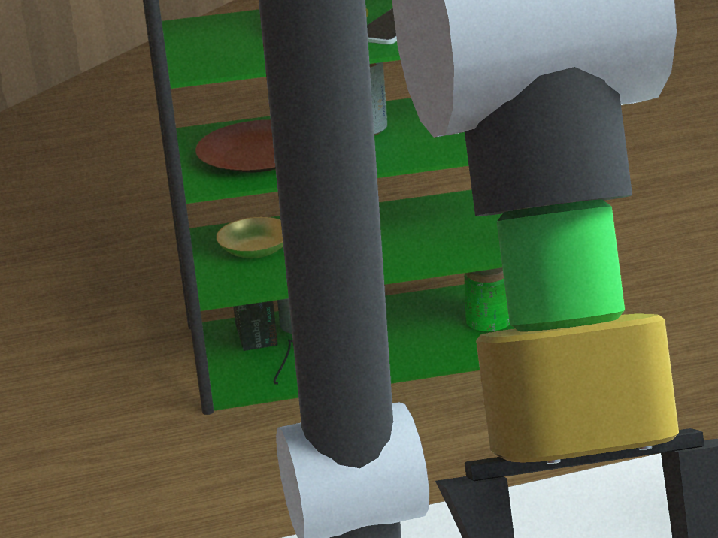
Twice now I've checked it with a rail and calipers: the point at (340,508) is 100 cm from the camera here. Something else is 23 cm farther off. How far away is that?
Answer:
123 cm.
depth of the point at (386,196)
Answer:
Roughly 330.5 cm.
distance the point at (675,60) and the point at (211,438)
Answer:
Roughly 178.5 cm.
